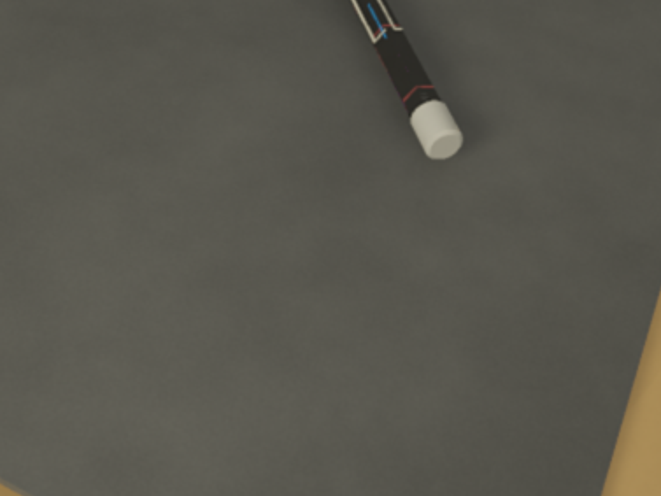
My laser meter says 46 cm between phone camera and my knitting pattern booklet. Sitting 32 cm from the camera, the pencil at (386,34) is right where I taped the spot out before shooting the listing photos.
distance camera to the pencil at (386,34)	32 cm
